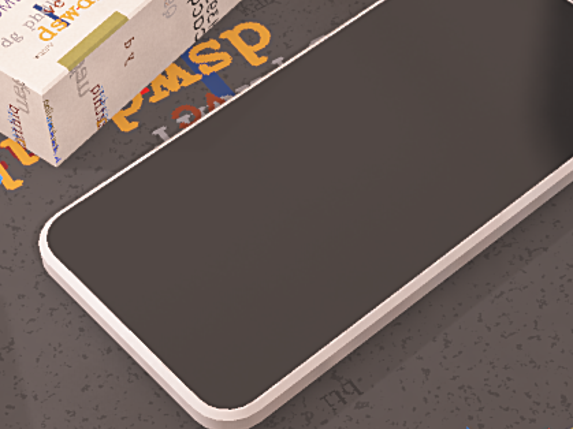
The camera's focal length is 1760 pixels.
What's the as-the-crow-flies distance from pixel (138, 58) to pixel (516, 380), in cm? 13.1
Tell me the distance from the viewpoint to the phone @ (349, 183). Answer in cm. 43.6
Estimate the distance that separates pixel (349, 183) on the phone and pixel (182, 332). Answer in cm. 5.9
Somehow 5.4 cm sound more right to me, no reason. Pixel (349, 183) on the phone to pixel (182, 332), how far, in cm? 5.9
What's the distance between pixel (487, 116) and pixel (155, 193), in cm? 8.7
